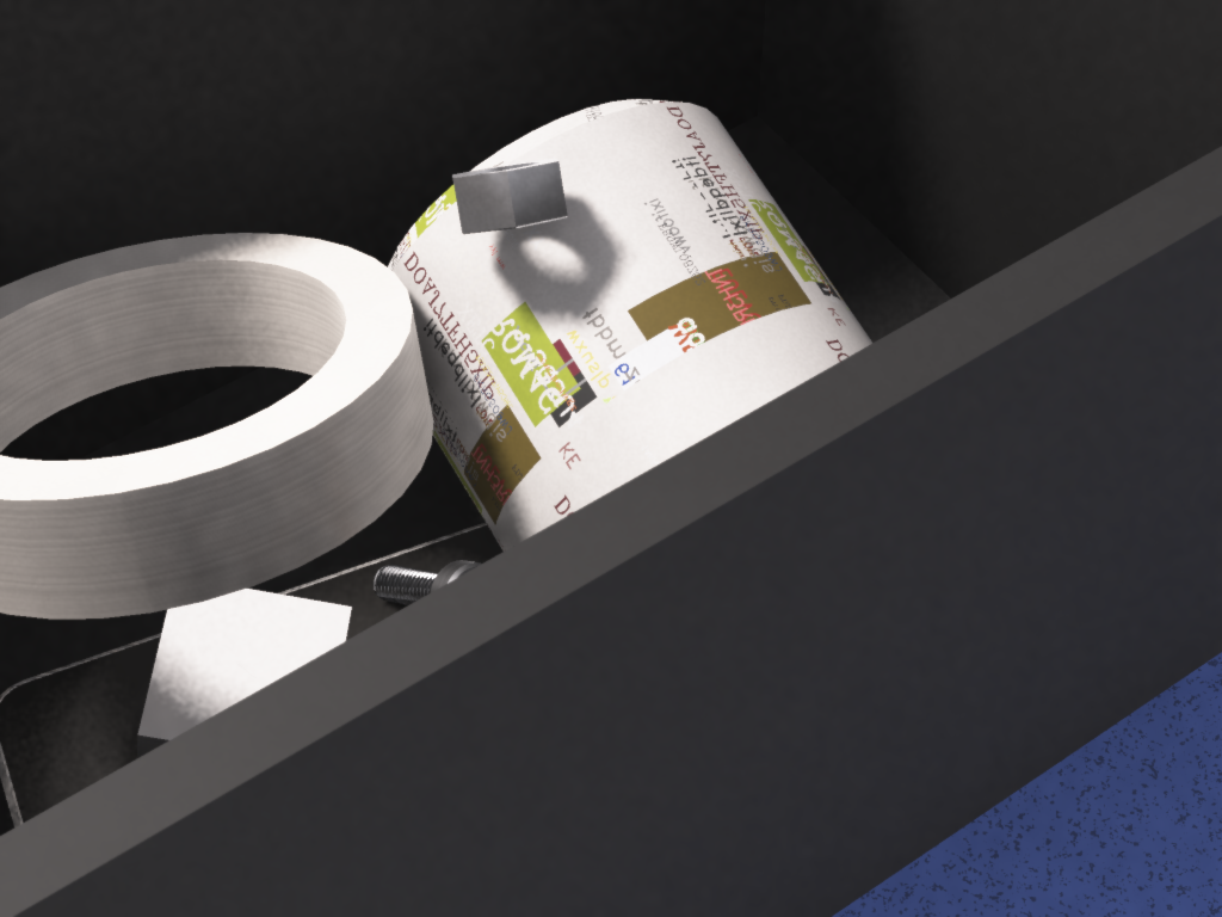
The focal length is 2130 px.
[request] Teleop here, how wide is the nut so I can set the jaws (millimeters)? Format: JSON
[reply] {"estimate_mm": 11}
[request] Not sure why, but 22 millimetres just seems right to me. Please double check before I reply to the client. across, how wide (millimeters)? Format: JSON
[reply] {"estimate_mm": 11}
